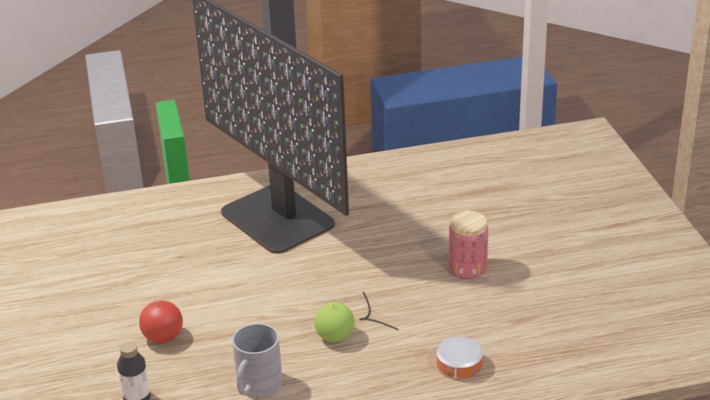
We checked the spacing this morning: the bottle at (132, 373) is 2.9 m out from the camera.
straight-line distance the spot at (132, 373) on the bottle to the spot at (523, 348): 0.94 m
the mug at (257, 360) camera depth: 2.9 m
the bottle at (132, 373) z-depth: 2.9 m
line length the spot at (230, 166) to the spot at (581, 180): 2.42 m
